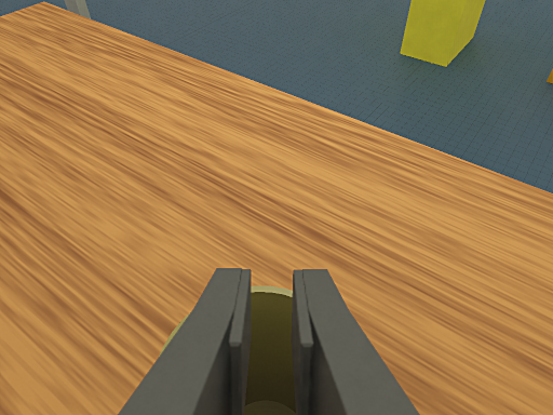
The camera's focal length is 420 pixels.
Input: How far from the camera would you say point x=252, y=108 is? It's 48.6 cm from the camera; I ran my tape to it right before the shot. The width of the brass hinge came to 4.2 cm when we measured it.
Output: 48.6 cm
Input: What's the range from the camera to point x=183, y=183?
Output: about 39.8 cm
